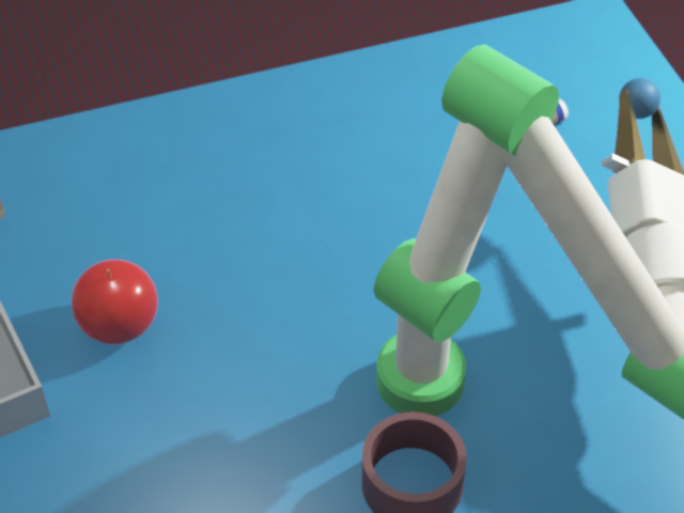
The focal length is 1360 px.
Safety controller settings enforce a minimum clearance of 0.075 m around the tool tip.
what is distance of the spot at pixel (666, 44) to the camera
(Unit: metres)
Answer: 2.52 m
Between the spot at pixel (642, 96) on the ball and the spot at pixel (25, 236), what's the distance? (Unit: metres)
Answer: 0.64 m
